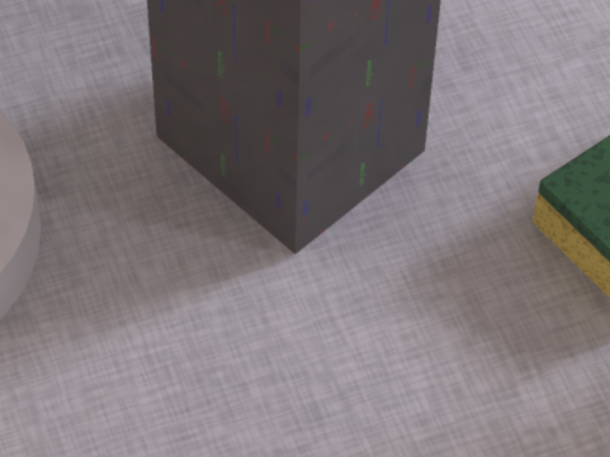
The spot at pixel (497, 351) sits 711 millimeters from the camera.
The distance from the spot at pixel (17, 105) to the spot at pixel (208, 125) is 87 millimeters.
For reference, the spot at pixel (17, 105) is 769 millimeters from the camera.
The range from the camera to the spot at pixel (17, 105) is 769 millimeters.
